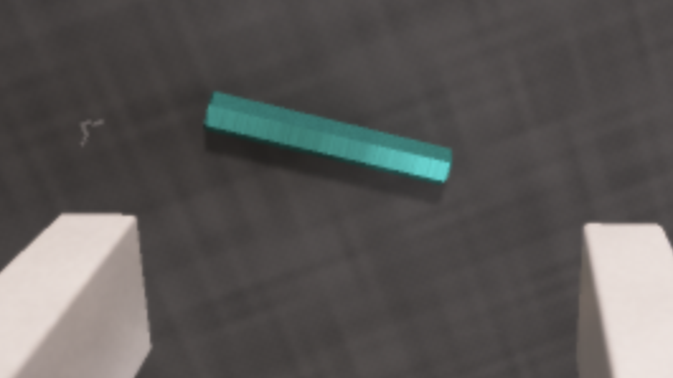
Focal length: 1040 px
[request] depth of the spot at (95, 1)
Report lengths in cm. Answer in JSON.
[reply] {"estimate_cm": 16.5}
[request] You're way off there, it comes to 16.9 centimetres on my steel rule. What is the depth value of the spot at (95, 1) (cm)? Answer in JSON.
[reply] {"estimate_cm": 16.9}
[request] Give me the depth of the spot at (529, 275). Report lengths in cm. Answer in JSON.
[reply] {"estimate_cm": 19}
